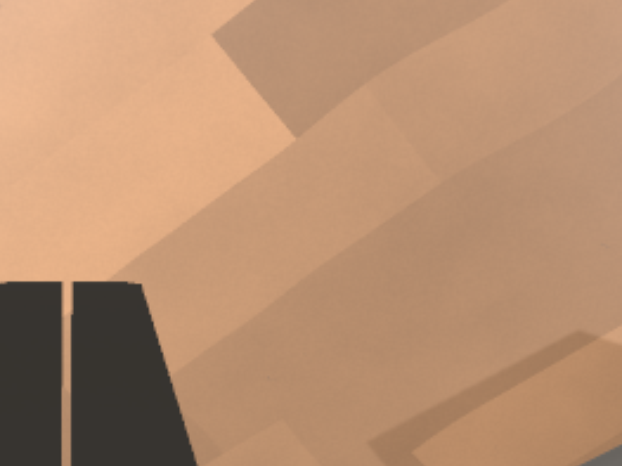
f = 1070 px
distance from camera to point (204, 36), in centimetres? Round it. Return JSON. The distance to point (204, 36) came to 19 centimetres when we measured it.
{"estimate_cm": 19}
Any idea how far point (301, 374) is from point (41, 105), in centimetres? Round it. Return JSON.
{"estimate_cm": 8}
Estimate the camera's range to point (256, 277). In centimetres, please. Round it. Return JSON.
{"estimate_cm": 22}
